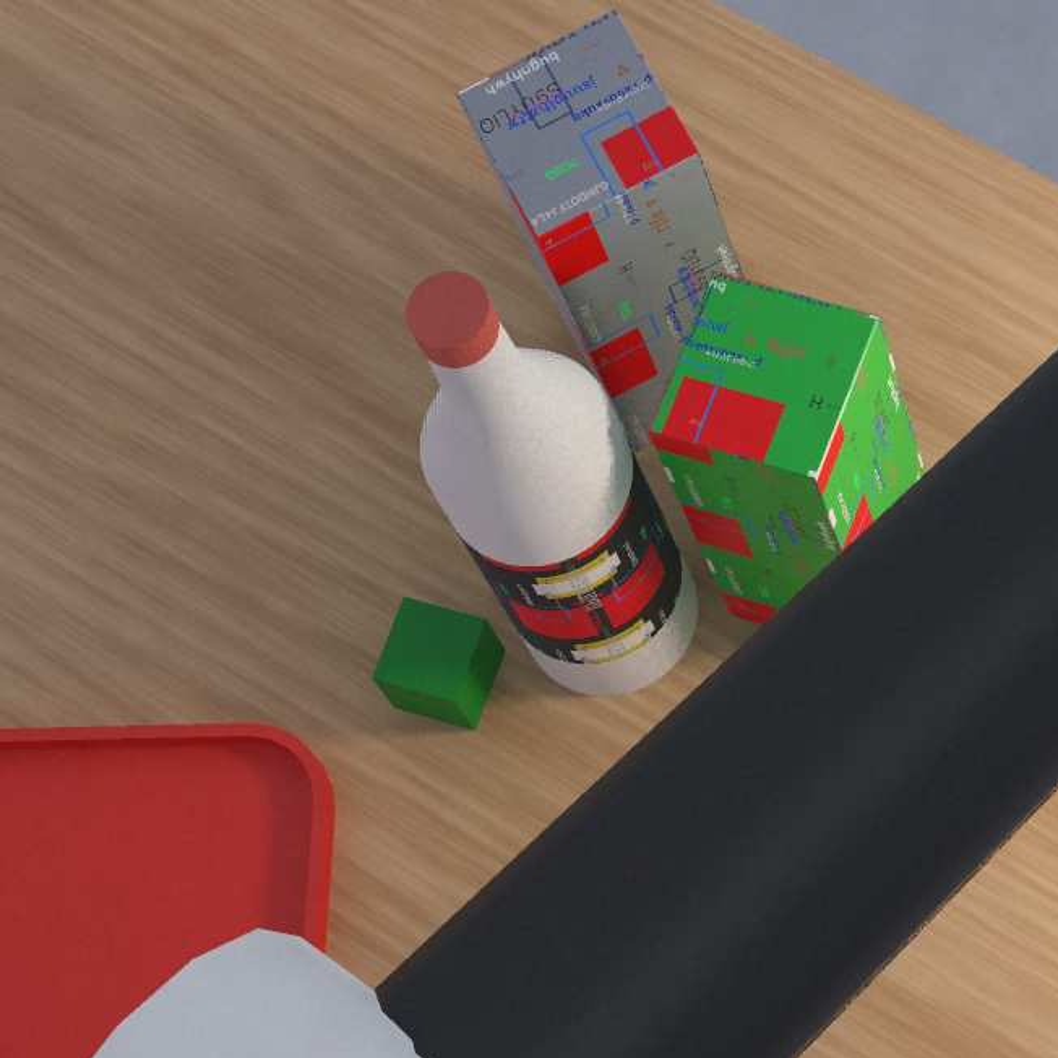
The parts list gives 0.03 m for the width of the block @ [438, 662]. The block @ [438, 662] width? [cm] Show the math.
Real size = 3.0 cm (as stated)
No estimate is needed, so the answer is 3.0 cm.
